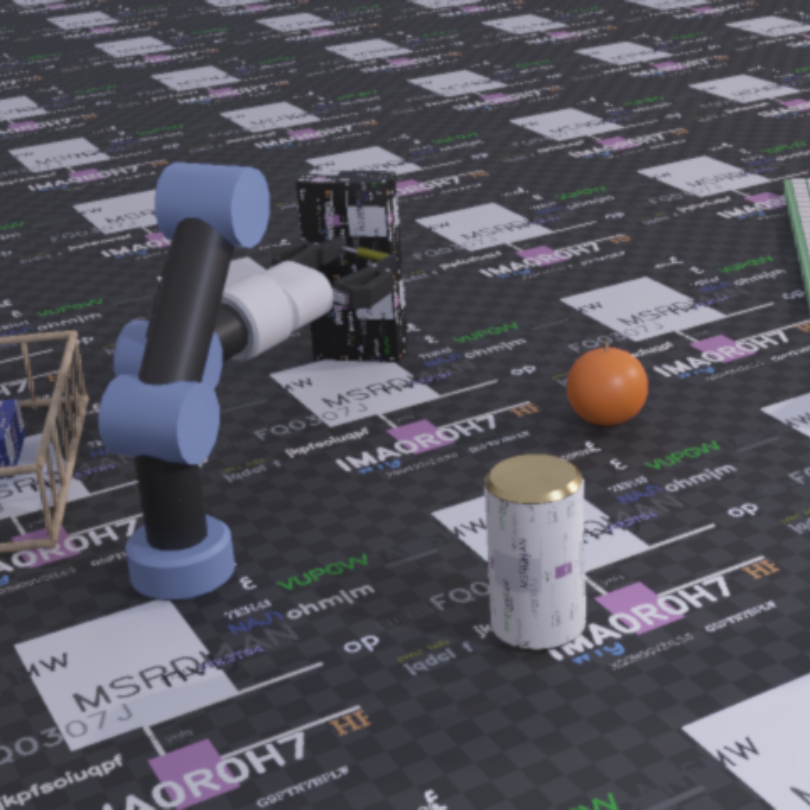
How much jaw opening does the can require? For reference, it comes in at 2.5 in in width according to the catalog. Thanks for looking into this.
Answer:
2.5 in
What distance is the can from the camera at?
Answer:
40.1 in
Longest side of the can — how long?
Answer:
5.3 in
